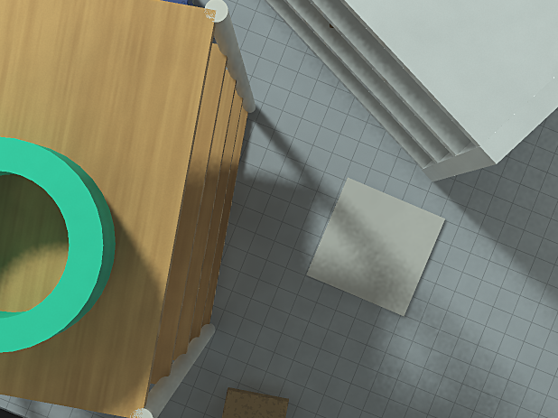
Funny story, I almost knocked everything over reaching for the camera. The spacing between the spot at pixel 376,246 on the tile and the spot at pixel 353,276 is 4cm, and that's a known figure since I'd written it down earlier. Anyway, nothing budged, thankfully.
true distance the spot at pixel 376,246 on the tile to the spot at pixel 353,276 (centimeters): 4
